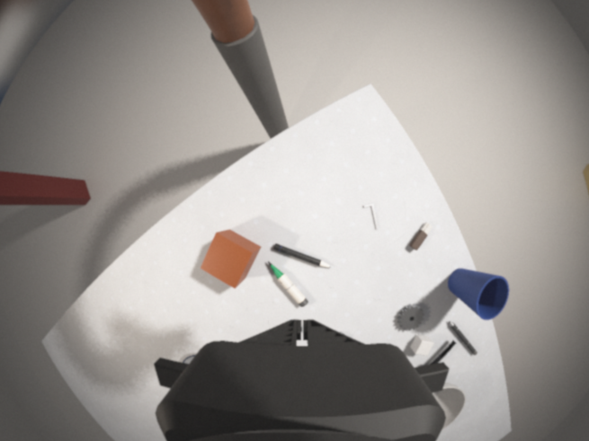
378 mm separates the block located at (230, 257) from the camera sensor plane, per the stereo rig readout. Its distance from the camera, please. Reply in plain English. According to the information above, 378 mm.
